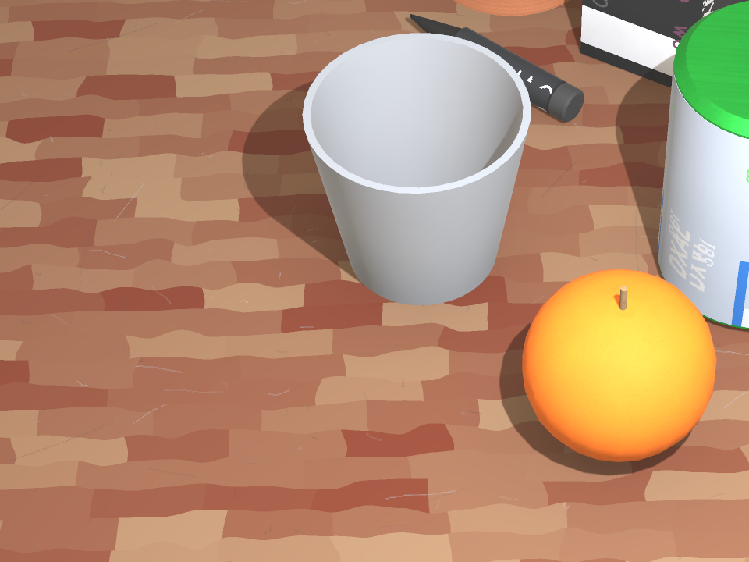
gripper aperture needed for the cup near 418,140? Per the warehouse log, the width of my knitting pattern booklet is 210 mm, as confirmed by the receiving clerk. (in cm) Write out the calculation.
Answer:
Distance from the camera ≈ 76.5 cm
Endpoints: (308, 140), (511, 191)
Size in the image = √((511 − 308)² + (191 − 140)²) = 209 px
Focal length ≈ 2070 px
Real size = distance from the camera × size in the image / focal length = 76.5 × 209 / 2070 = 7.7 cm
